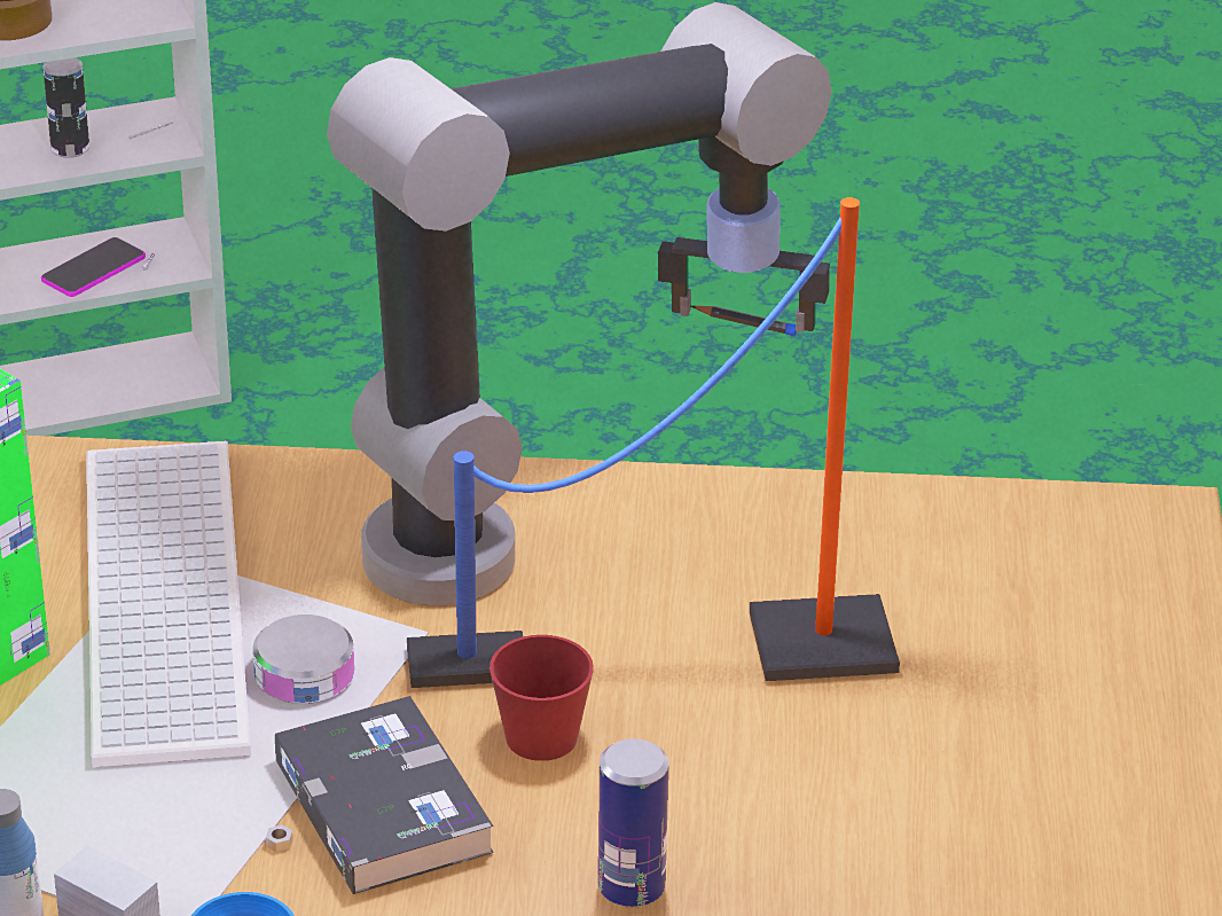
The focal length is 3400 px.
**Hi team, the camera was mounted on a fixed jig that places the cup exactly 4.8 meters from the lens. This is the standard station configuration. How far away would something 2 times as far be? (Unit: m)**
9.6 meters.

